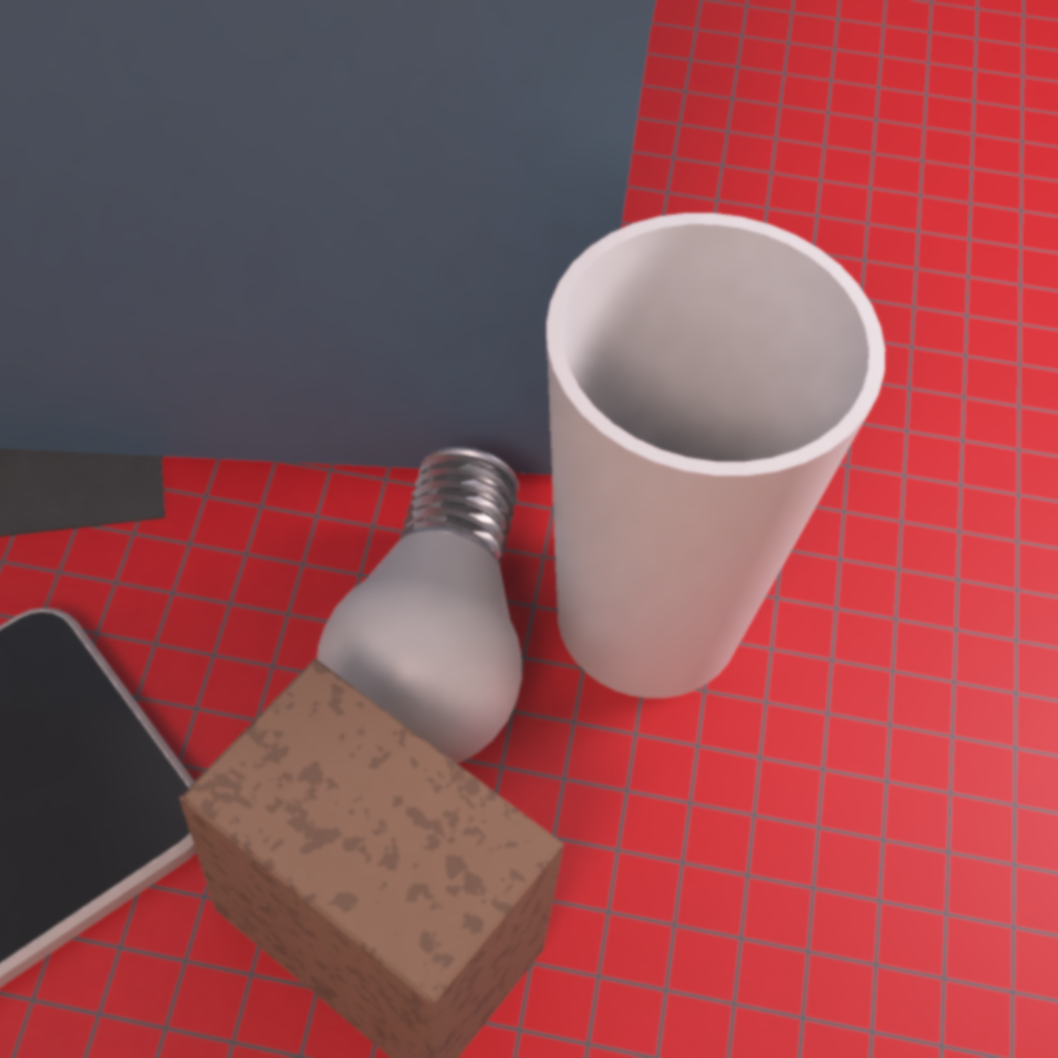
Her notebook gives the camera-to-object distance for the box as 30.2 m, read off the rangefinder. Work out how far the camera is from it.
I think there's been a mix-up: it looks like 30.2 centimetres, not 30.2 m.

